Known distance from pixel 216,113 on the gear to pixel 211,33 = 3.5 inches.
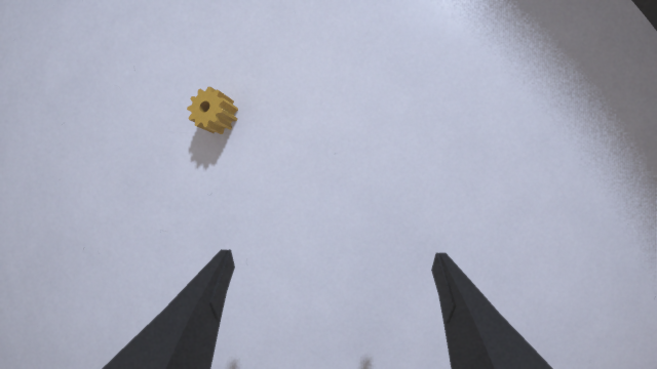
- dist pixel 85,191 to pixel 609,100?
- It comes to 18.6 inches.
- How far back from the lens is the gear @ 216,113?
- That's 8.6 inches.
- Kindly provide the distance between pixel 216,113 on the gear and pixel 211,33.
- I get 3.5 inches.
